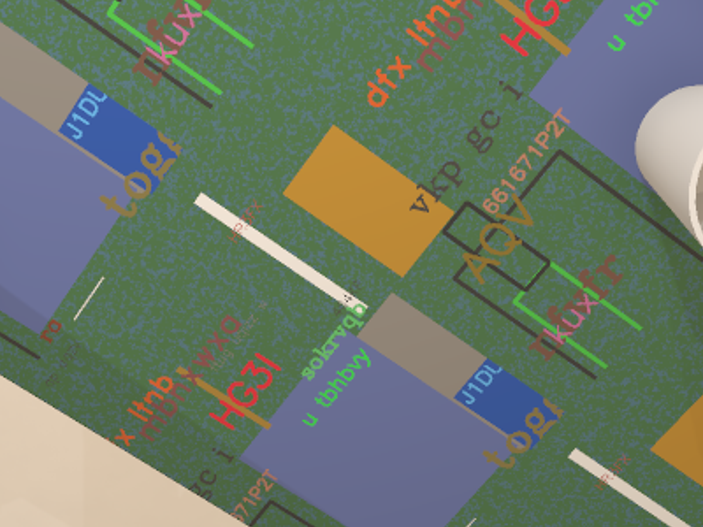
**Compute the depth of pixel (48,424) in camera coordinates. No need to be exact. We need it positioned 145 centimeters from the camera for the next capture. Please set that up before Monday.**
121 centimeters

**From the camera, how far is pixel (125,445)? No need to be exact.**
53 centimeters

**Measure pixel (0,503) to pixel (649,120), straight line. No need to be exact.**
114 centimeters

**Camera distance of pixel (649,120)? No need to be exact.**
46 centimeters

